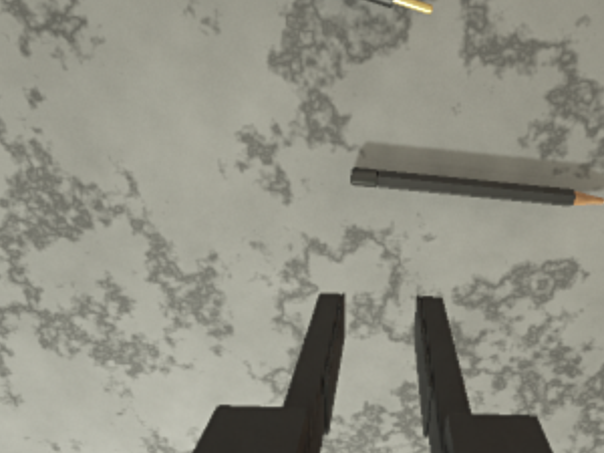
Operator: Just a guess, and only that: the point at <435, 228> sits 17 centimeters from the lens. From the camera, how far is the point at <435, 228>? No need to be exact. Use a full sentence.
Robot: The point at <435, 228> has a depth from the camera of 19 centimeters.
